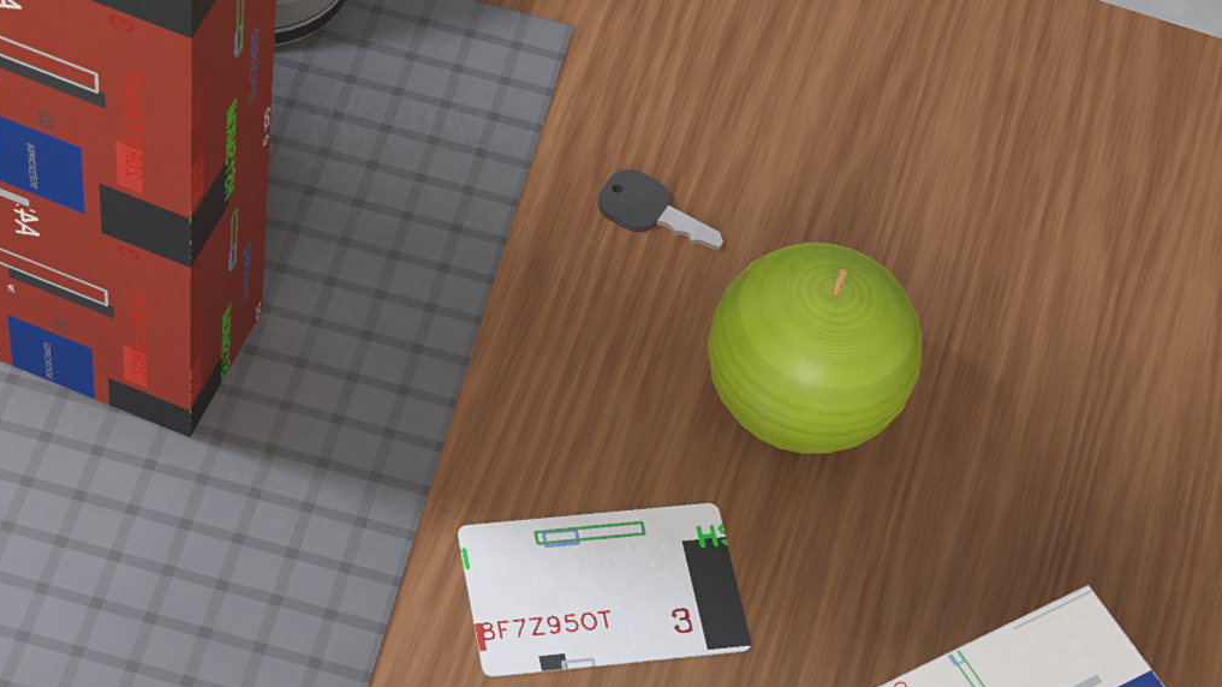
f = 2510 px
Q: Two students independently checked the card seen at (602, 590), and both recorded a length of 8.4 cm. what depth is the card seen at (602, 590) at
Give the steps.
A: True size = 8.4 cm (from the question)
Opposite edges: (469, 602), (735, 575)
Size in pixels = sqrt((735 - 469)^2 + (602 - 575)^2) = 267 px
Distance from the camera = focal length * true size / size in pixels = 2510 * 8.4 / 267 = 79.0 cm
